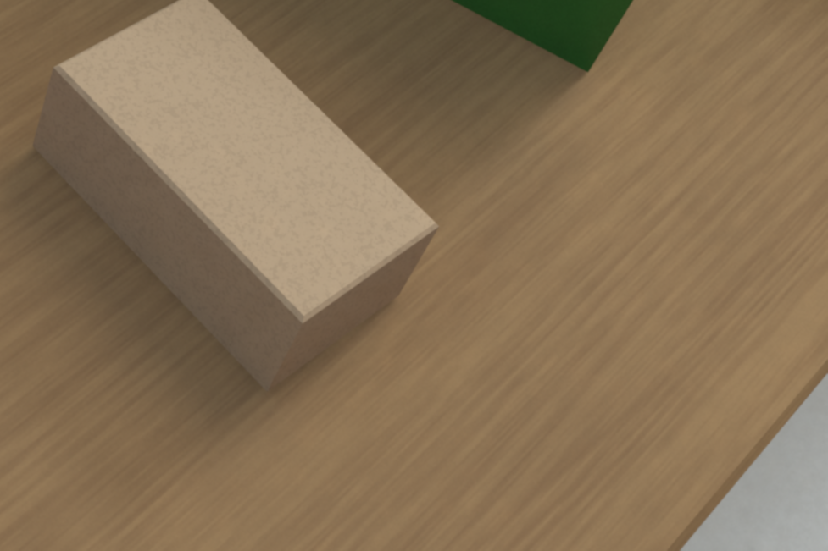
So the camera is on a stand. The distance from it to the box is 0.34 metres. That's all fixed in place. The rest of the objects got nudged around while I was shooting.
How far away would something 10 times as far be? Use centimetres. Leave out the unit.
340
